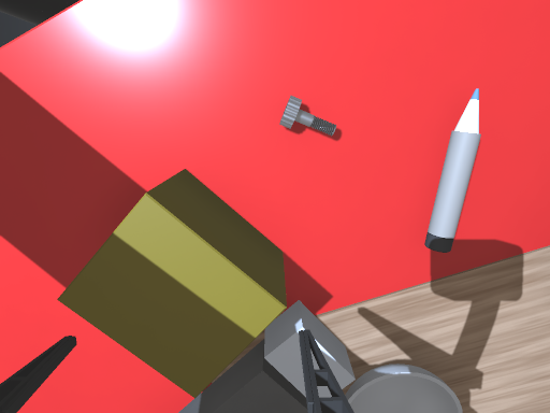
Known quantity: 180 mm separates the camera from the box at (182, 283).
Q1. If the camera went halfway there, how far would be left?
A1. Going by the figure you gave, it's 90 mm.

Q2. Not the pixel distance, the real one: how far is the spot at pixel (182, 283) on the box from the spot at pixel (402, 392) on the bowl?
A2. I get 210 mm.

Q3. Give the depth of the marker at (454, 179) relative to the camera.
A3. The depth is 232 mm.

